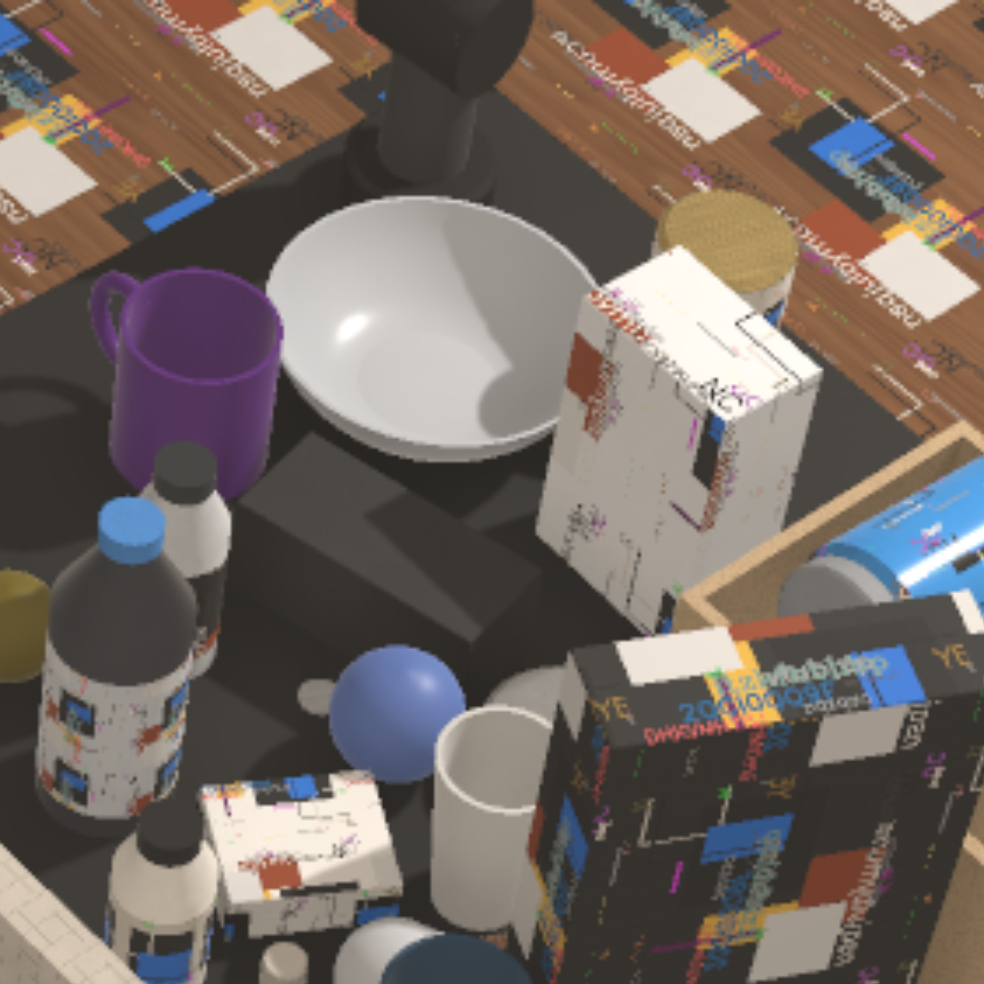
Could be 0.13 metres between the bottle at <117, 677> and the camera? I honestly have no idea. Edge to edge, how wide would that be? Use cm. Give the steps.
Distance ≈ 213.8 cm
Edges: (47, 660), (187, 674)
Span in the image = √((187 - 47)² + (674 - 660)²) = 141 px
Focal length ≈ 4630 px
Actual span = distance × span in the image / focal length = 213.8 × 141 / 4630 = 6.5 cm
